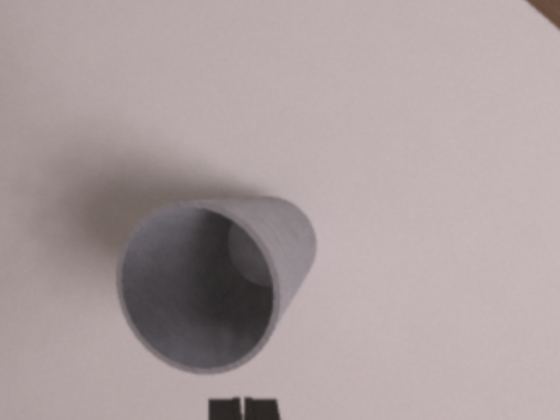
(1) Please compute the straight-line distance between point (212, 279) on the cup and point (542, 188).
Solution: About 0.181 metres.
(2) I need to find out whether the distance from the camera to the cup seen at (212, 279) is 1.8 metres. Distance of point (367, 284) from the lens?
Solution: Roughly 0.412 metres from the viewpoint.
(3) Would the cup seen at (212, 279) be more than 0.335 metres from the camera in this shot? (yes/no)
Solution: yes
